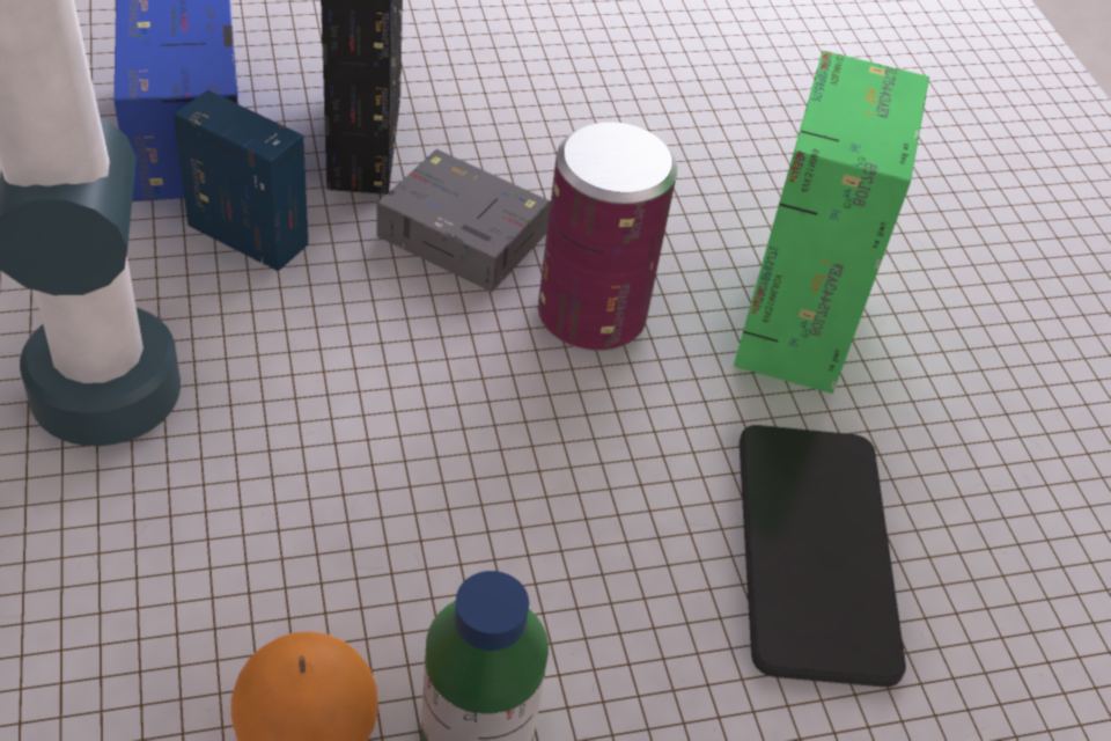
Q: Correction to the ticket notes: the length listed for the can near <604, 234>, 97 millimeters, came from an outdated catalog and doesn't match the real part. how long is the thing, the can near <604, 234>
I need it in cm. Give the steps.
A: Distance ≈ 78.4 cm
Edge pixels: (580, 347), (624, 124)
Size in the image = sqrt((624 - 580)^2 + (347 - 124)^2) = 227 px
Focal length ≈ 1390 px
Real size = distance * size in the image / focal length = 78.4 * 227 / 1390 = 12.8 cm
